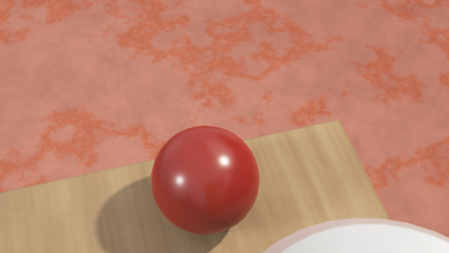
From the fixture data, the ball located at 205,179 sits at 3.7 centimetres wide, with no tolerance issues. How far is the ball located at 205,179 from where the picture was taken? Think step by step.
Physical size ≈ 3.7 cm, as given
Endpoints: (151, 173), (258, 186)
Size in the image = sqrt((258 - 151)^2 + (186 - 173)^2) = 108 px
Focal length ≈ 680 px
Distance from the camera = focal length * physical size / size in the image = 680 * 3.7 / 108 = 23.3 cm
